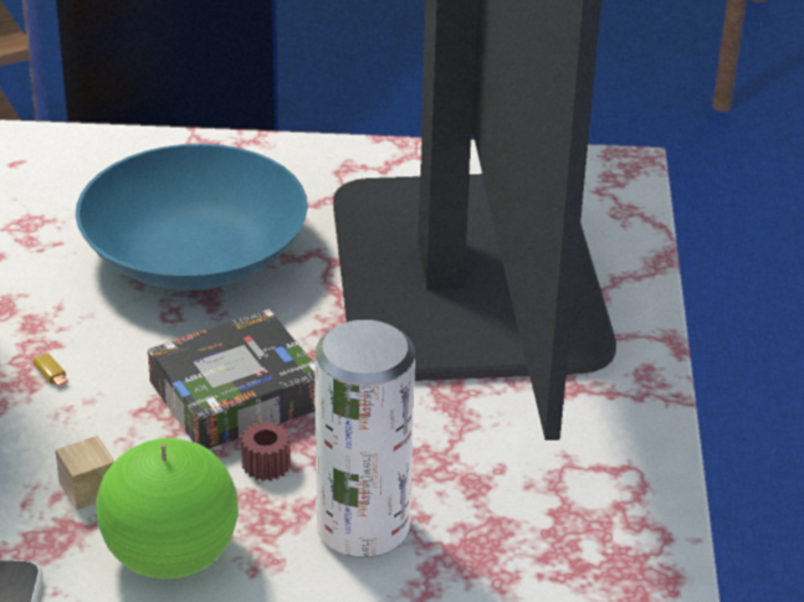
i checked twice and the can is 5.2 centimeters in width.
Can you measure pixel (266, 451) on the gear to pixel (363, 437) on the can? 11.4 centimeters.
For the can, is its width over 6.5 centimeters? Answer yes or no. No.
